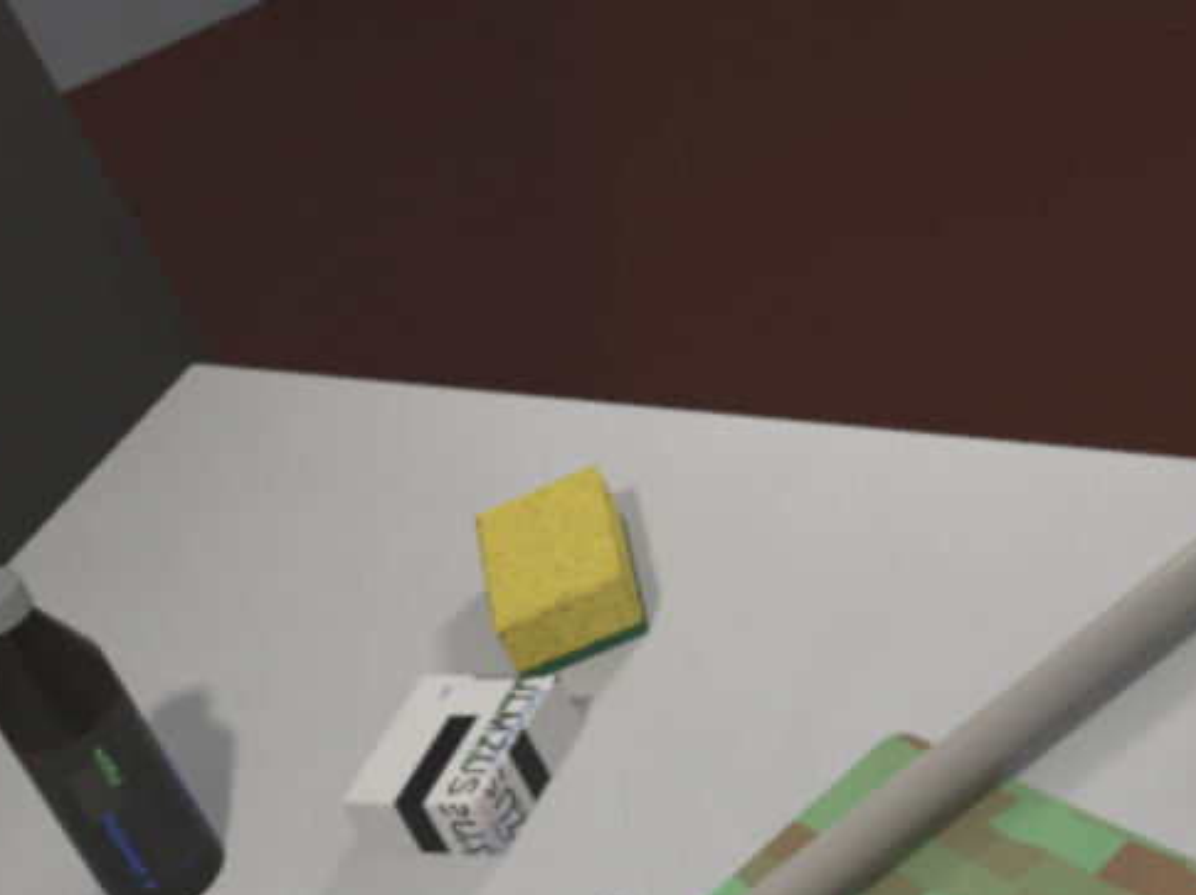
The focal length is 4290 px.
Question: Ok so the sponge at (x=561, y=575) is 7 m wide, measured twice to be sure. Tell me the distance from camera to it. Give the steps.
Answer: 7 m can't be right, so I'll go by the picture.
Real size: about 6.7 cm
Opposite edges: (489, 604), (629, 545)
Size in pixels = sqrt((629 - 489)^2 + (604 - 545)^2) = 152 px
Distance = focal length * real size / size in pixels = 4290 * 6.7 / 152 = 189.1 cm
